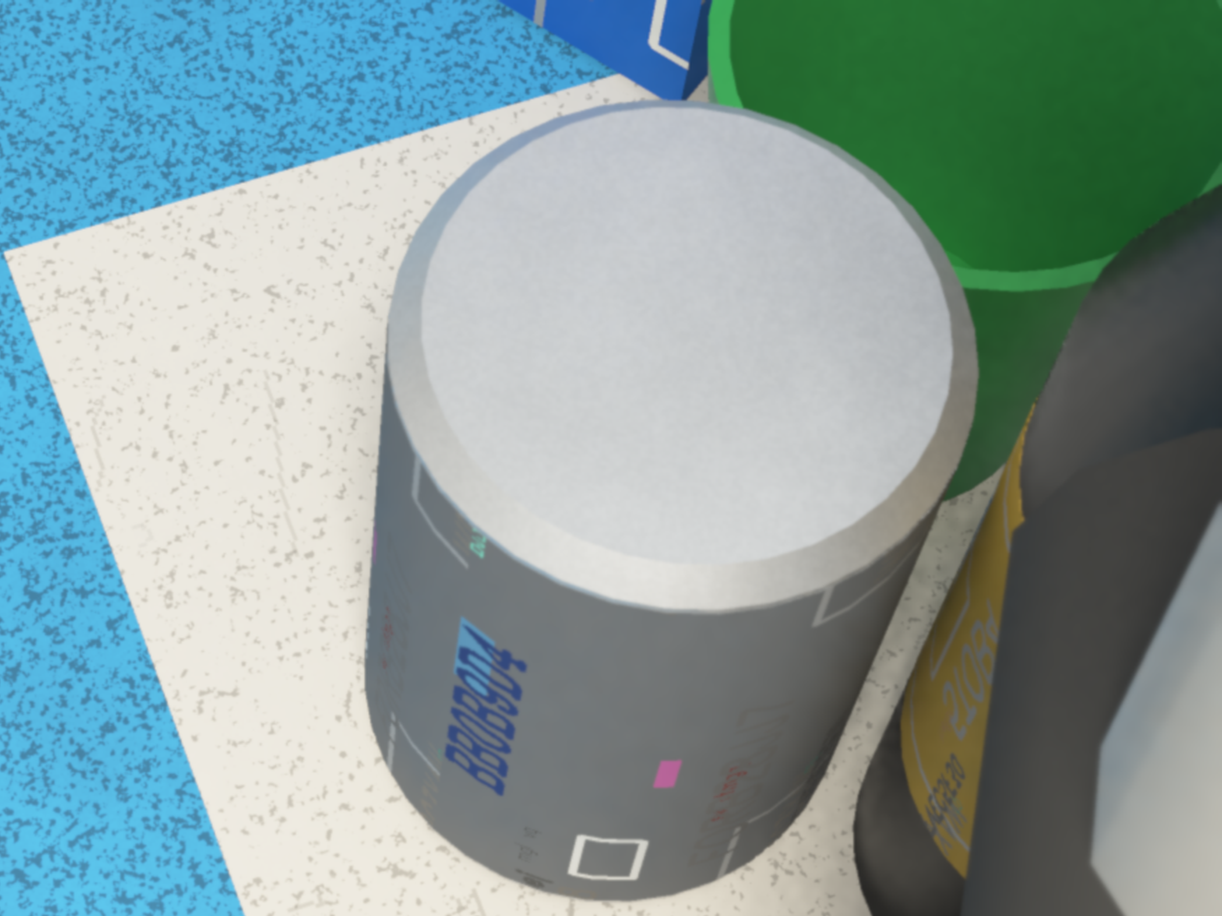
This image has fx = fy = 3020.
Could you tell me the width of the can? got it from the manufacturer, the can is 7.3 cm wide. 7.3 cm
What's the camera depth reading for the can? 36.3 cm
